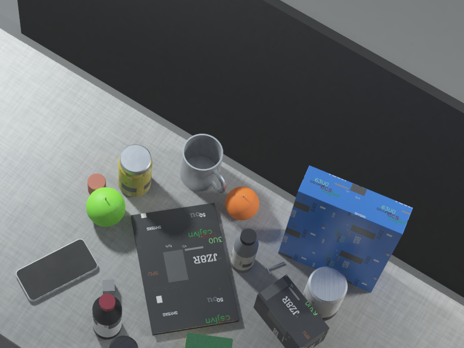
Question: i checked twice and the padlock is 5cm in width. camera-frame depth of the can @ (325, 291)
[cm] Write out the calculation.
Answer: Physical span ≈ 7.3 cm
Edges: (306, 283), (342, 301)
Span in the image = sqrt((342 - 306)^2 + (301 - 283)^2) = 40 px
Focal length ≈ 1310 px
Distance from the camera = focal length * physical span / span in the image = 1310 * 7.3 / 40 = 239.1 cm
